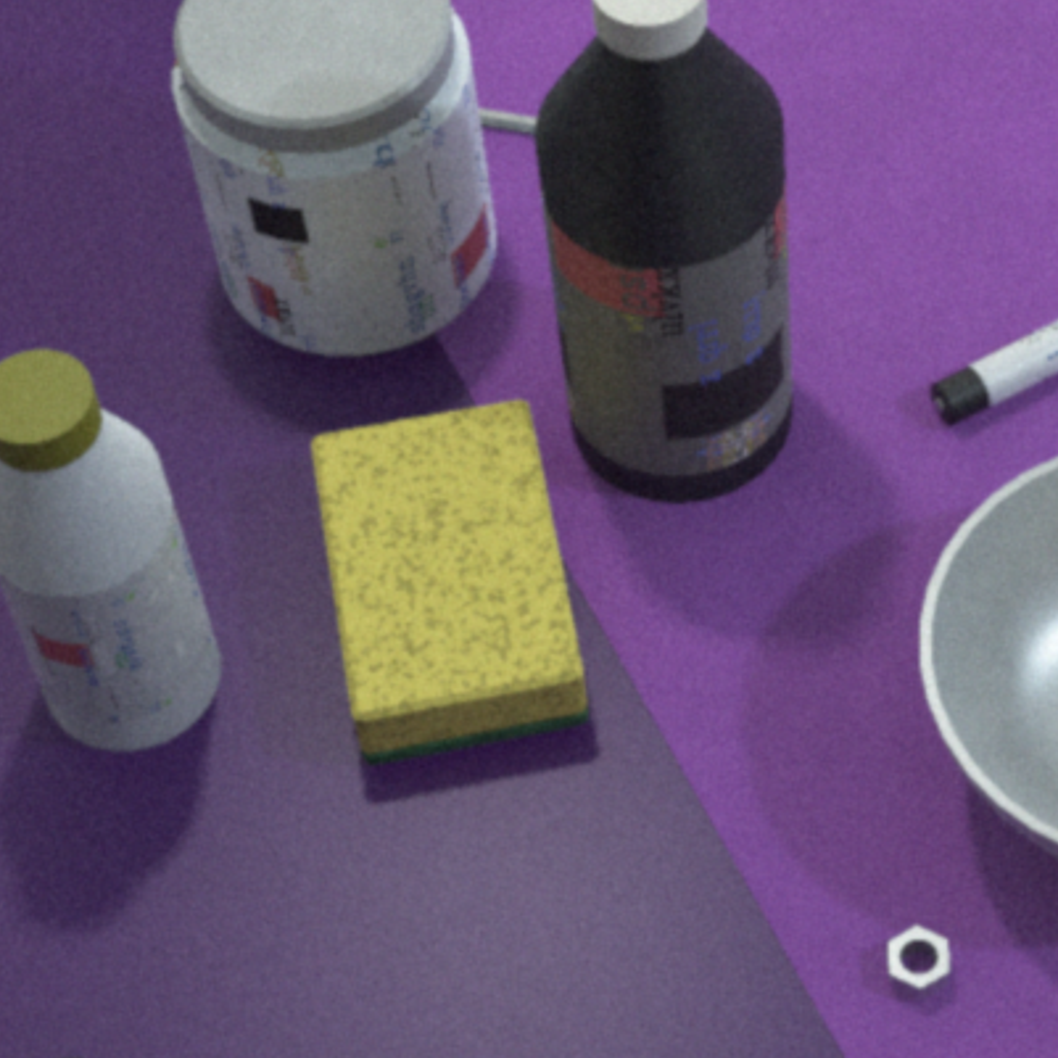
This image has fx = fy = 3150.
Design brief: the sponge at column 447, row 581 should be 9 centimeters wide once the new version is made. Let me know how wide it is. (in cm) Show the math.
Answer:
Depth ≈ 90.8 cm
Endpoints: (337, 601), (560, 561)
Apparent span = sqrt((560 - 337)^2 + (601 - 561)^2) = 227 px
Physical span = depth * apparent span / focal length = 90.8 * 227 / 3150 = 6.5 cm
